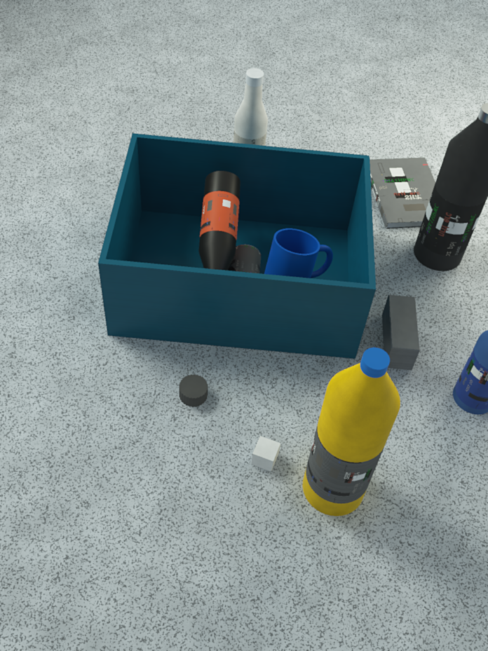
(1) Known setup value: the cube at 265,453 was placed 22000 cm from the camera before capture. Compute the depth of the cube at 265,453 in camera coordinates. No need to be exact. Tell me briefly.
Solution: It looks closer to 107 cm, so I'd double-check that 22000 cm.
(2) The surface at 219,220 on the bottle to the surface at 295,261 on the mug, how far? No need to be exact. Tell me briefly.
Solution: Estimated: 17 cm.
